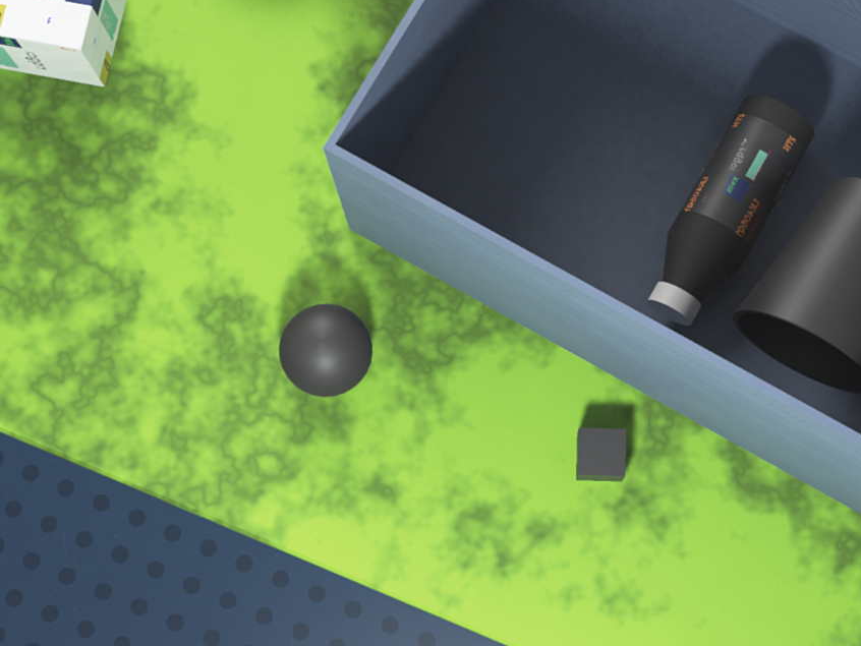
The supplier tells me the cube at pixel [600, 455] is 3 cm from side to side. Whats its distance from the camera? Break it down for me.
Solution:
True size = 3.0 cm (your figure)
Edge pixels: (576, 454), (625, 455)
Size in the image = √((625 − 576)² + (455 − 454)²) = 49 px
Focal length ≈ 1760 px
Distance from the camera = focal length × true size / size in the image = 1760 × 3.0 / 49 = 107.8 cm
